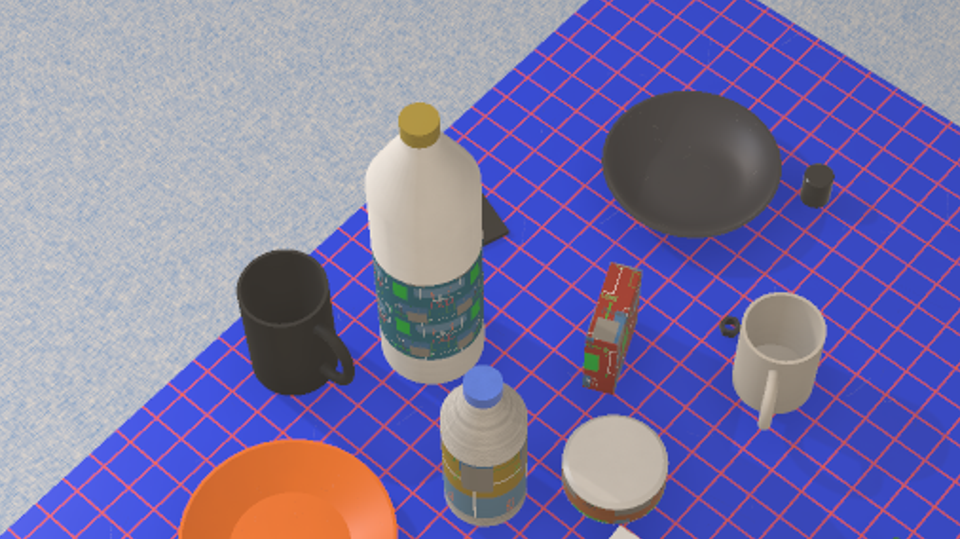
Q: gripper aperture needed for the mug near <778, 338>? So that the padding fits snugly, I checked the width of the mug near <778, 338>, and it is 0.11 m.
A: 0.11 m
